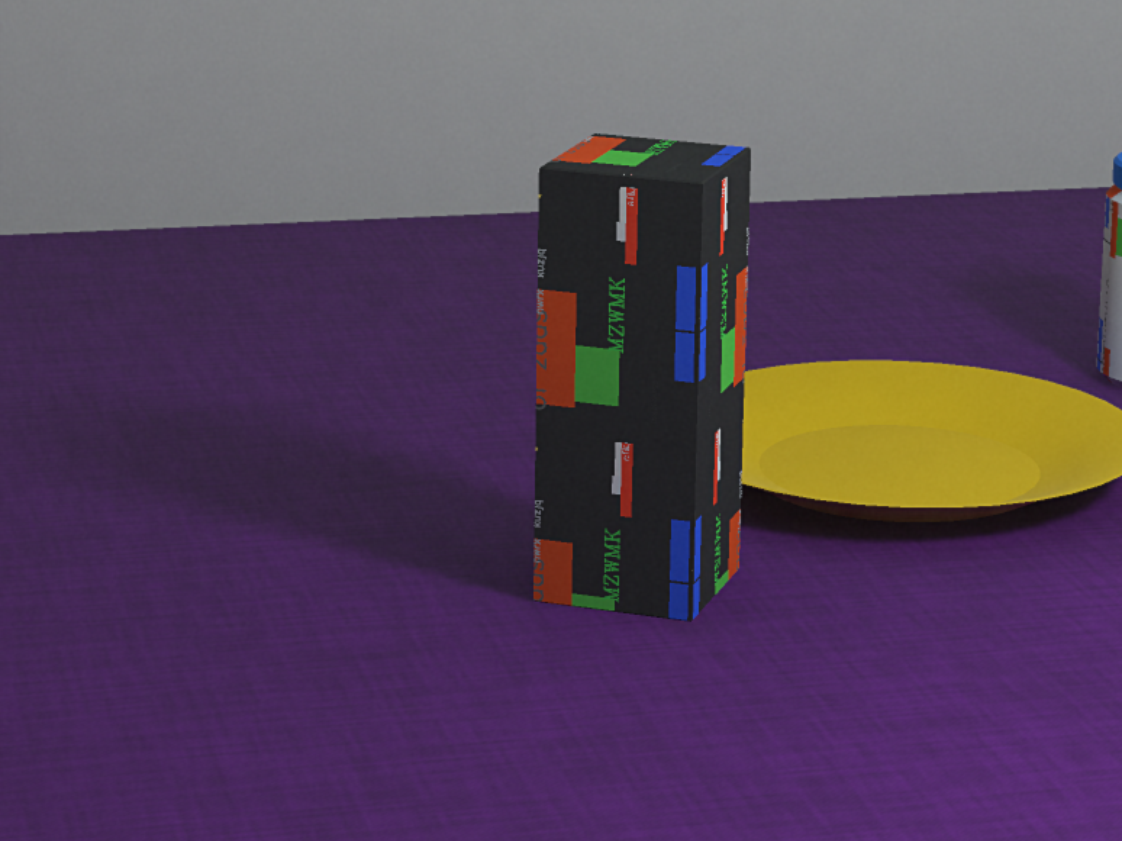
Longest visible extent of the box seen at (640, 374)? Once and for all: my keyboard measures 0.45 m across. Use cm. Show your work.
Depth: about 152.0 cm
Edge pixels: (632, 613), (645, 138)
Apparent size = sqrt((645 - 632)^2 + (613 - 138)^2) = 475 px
Focal length: about 3530 px
True size = depth * apparent size / focal length = 152.0 * 475 / 3530 = 20.5 cm
